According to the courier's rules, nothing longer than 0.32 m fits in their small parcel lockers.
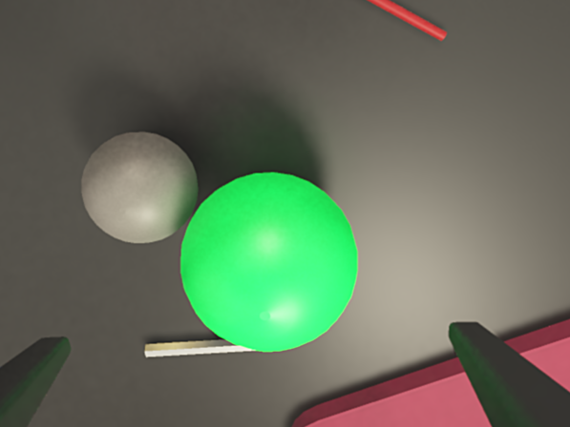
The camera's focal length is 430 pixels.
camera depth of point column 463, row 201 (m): 0.19
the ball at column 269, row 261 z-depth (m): 0.13
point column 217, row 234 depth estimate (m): 0.14
